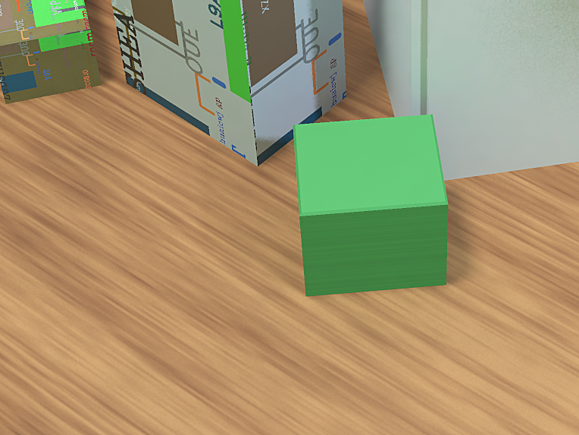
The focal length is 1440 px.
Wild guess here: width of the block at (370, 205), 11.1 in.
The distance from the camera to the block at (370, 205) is 22.4 in.
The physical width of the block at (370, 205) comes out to 2.3 in.
